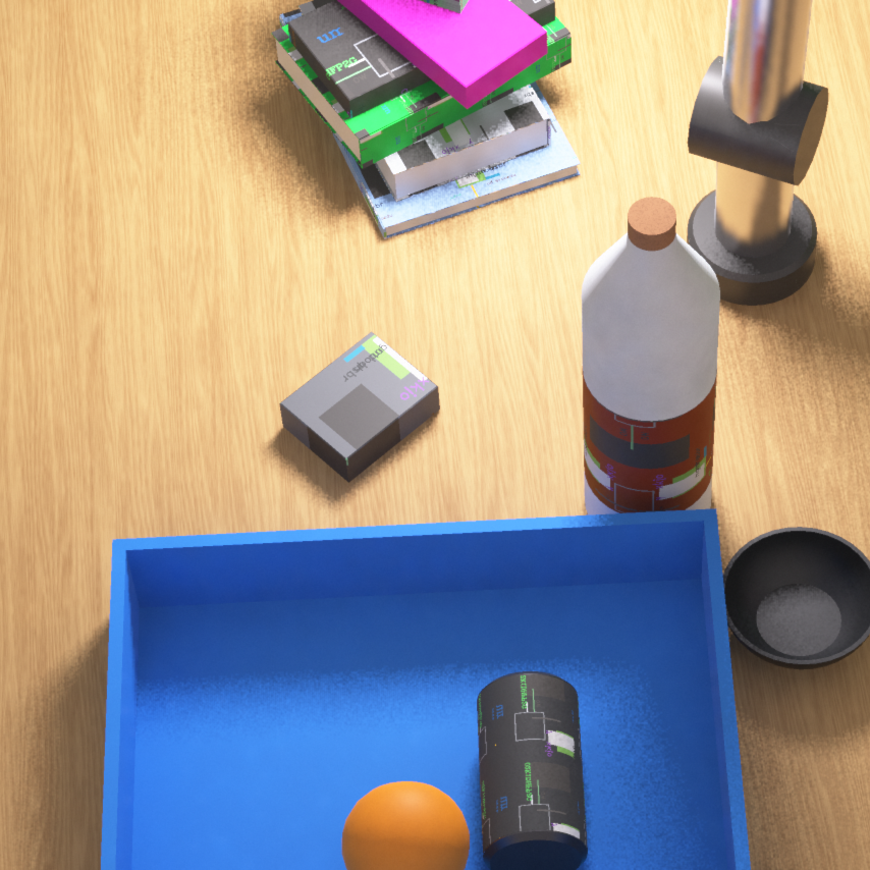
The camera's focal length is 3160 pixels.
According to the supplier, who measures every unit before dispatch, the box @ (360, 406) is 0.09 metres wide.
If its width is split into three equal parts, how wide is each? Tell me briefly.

It works out to 0.03 metres.

